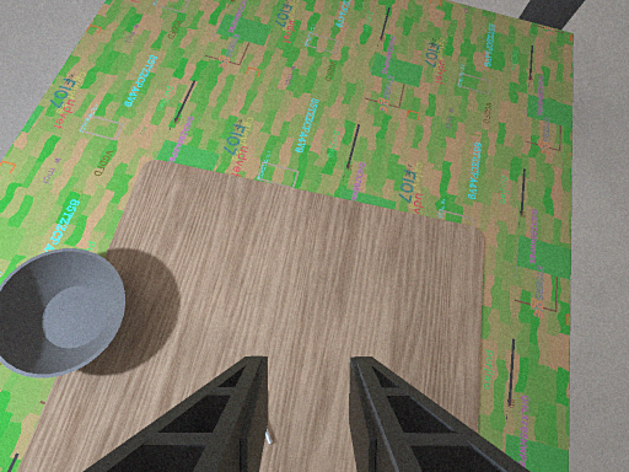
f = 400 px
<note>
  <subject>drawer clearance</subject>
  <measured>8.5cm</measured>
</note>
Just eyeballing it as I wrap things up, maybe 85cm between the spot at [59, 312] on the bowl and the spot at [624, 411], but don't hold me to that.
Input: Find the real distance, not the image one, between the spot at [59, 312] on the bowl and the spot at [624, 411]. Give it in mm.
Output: 1643
